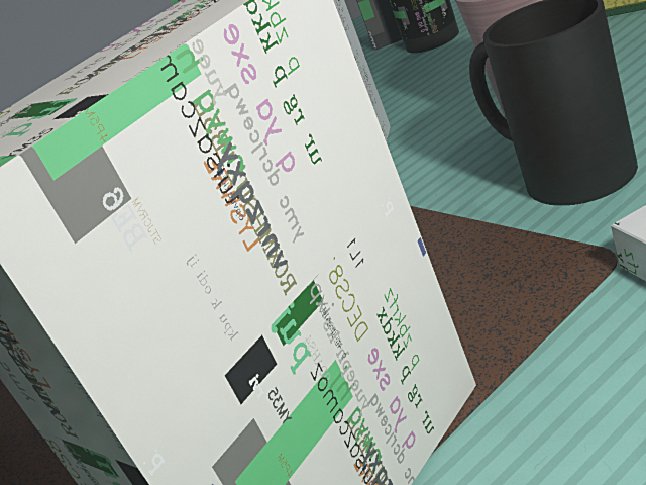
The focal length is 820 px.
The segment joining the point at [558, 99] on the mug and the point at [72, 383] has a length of 12.8 in.
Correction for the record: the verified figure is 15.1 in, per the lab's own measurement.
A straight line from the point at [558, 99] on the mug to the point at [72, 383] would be 15.1 in long.
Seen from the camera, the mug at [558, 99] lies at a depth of 21.3 in.
